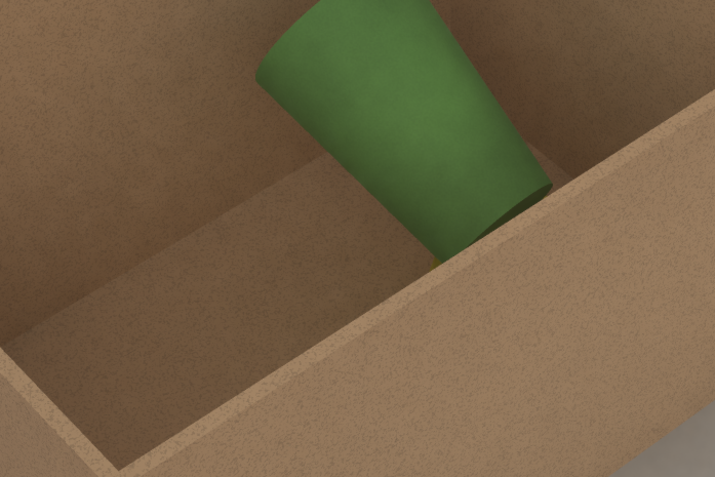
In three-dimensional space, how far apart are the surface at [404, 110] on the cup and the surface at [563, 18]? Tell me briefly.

Approximately 115 mm.

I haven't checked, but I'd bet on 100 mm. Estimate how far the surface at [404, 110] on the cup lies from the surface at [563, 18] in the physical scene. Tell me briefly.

approx 115 mm

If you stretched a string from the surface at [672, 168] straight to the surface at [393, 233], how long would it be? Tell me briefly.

roughly 206 mm

